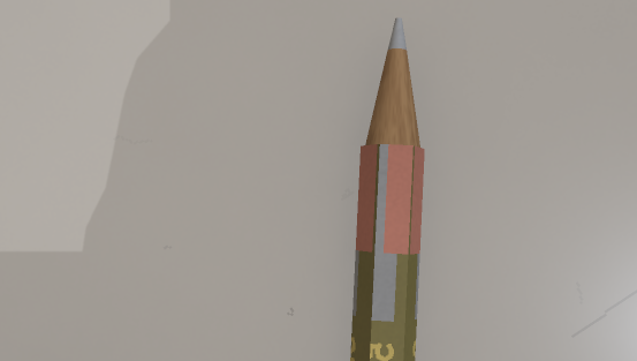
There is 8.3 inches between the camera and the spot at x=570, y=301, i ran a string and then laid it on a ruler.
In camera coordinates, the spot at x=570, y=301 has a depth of 8.3 inches.
